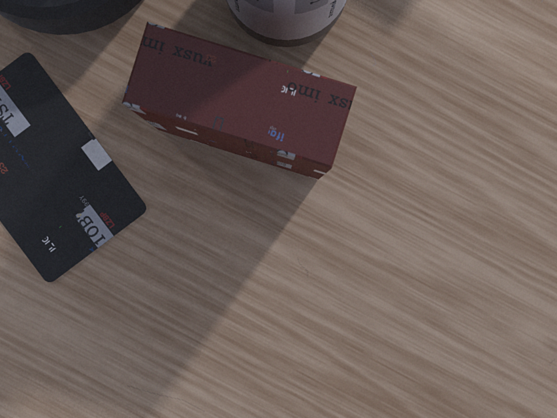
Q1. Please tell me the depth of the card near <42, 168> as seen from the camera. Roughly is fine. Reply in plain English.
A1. The range from the camera to the card near <42, 168> is 36 cm.

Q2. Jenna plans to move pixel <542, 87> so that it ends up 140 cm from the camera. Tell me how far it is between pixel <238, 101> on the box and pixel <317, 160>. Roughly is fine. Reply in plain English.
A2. Taking depth into account, pixel <238, 101> on the box and pixel <317, 160> are 3 cm apart.

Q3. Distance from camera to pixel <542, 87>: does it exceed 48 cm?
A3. No.

